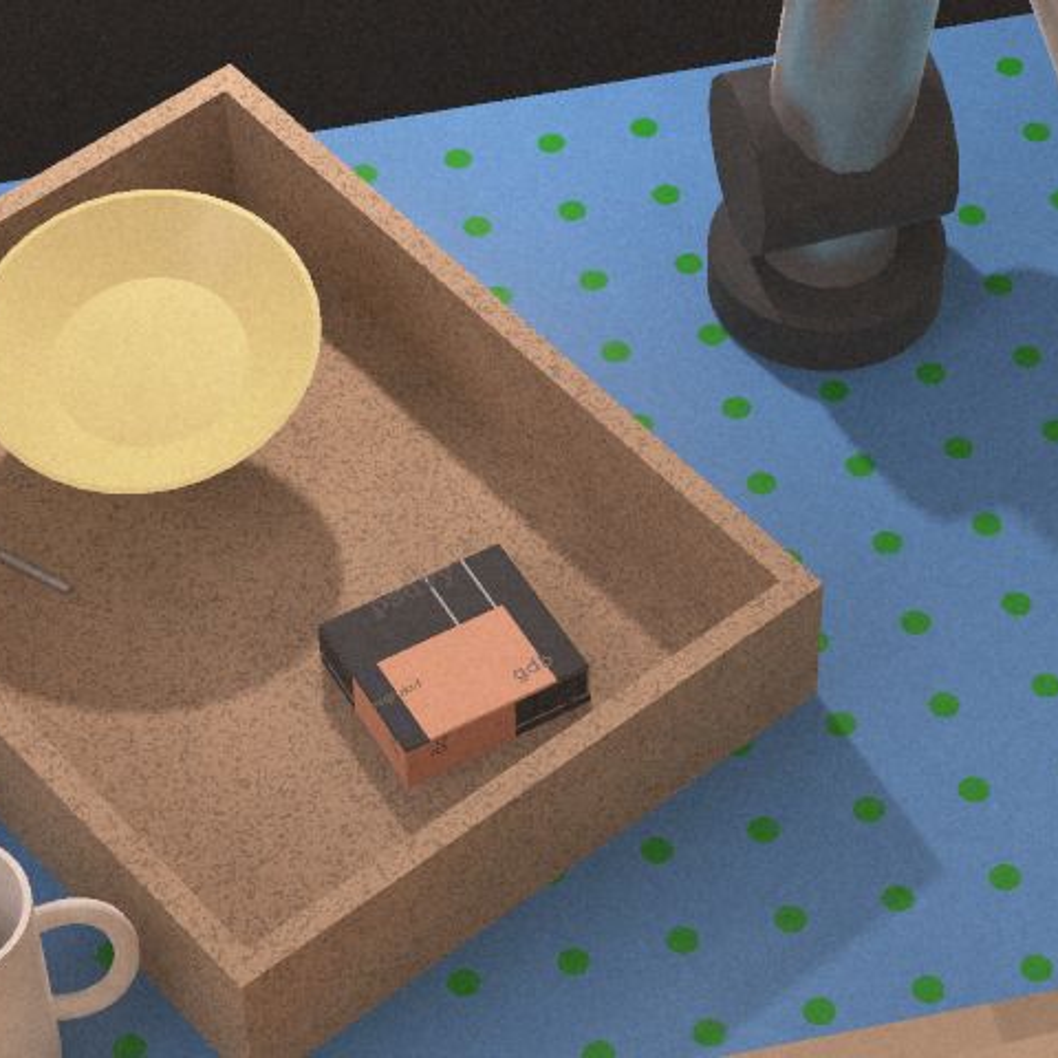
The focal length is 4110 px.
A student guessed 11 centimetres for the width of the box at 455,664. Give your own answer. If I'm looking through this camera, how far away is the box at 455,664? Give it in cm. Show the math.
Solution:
True size ≈ 9.2 cm
Opposite edges: (355, 710), (552, 616)
Size in the image = √((552 − 355)² + (710 − 616)²) = 218 px
Depth = focal length × true size / size in the image = 4110 × 9.2 / 218 = 173.4 cm
